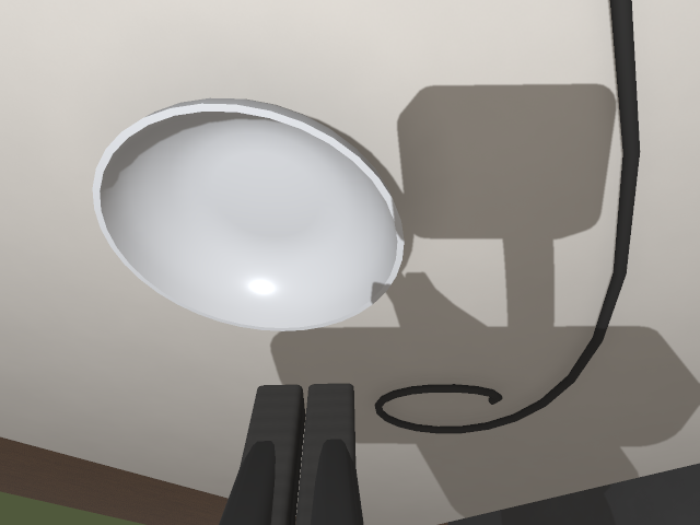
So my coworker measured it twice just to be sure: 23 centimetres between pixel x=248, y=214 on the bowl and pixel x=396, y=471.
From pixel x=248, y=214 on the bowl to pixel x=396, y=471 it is 23 centimetres.
